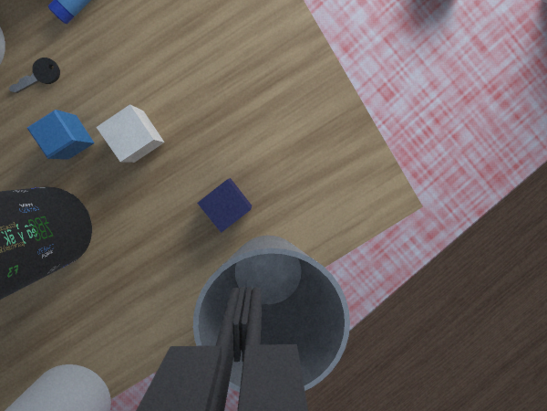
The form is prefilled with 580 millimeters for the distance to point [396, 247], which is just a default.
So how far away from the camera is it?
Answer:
303 millimeters
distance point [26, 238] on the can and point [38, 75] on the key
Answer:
142 millimeters
